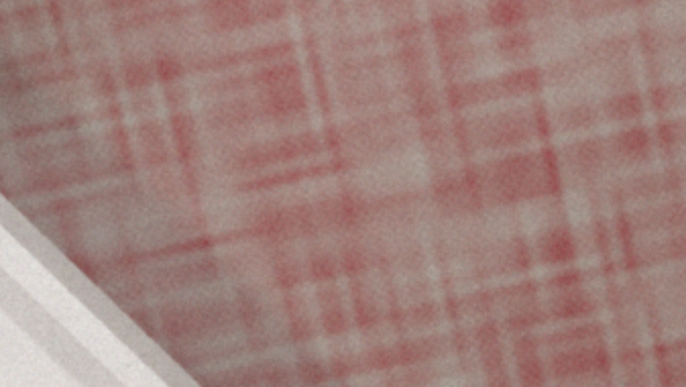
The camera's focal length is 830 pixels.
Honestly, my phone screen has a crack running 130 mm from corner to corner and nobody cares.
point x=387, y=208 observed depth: 205 mm
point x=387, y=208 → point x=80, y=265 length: 78 mm
